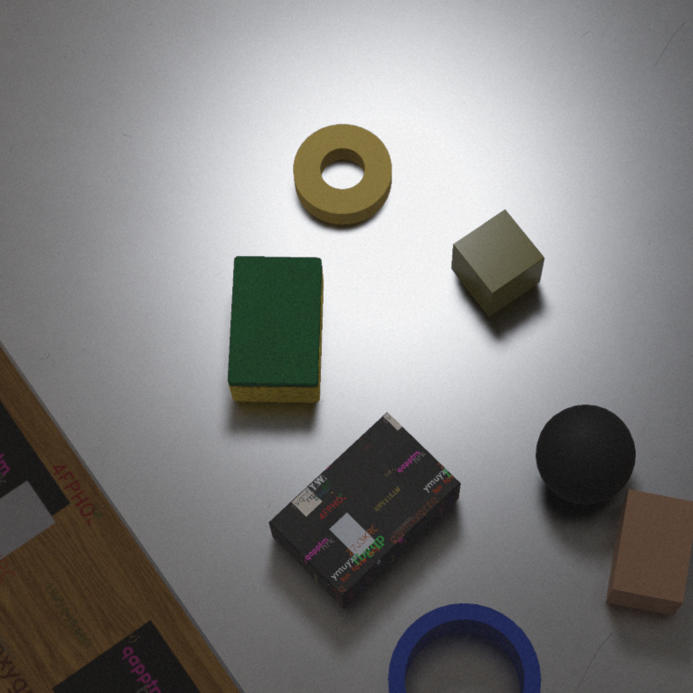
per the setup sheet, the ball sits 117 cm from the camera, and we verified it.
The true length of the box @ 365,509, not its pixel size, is 11 cm.
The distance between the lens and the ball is 117 cm.
